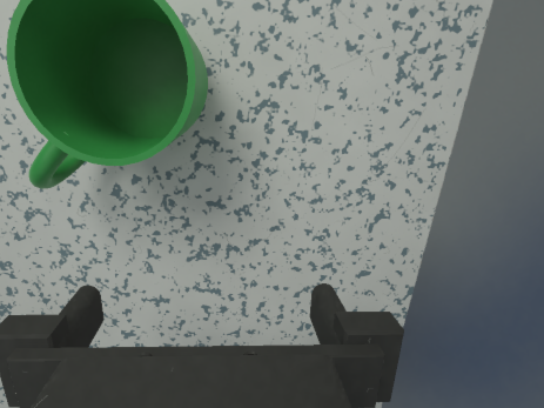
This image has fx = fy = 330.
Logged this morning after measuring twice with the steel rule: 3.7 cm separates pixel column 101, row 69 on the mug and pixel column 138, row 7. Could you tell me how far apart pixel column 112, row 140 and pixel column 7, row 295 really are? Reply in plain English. Straight line: 12.8 cm.
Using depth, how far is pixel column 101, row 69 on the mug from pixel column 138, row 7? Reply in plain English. According to the information above, 3.7 cm.
